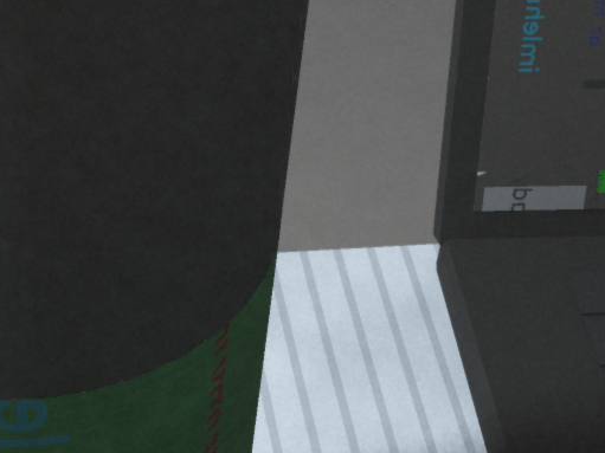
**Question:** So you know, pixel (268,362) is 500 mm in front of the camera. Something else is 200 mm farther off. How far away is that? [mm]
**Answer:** 700 mm

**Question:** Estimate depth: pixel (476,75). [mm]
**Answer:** about 505 mm

